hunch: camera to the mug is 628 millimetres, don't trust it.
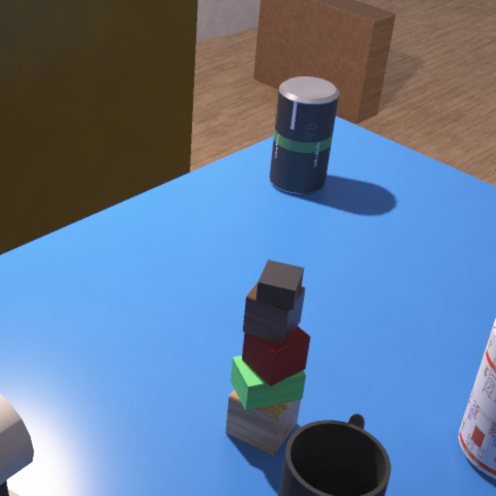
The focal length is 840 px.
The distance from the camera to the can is 927 millimetres.
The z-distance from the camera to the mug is 591 millimetres.
